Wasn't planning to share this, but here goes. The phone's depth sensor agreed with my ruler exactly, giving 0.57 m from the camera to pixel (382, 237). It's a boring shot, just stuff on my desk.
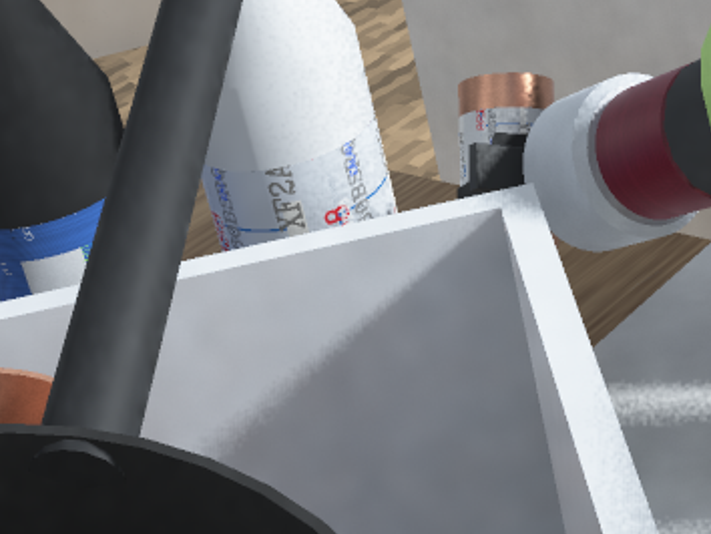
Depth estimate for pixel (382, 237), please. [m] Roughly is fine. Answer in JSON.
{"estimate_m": 0.57}
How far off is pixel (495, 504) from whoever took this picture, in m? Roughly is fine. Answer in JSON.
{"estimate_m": 0.62}
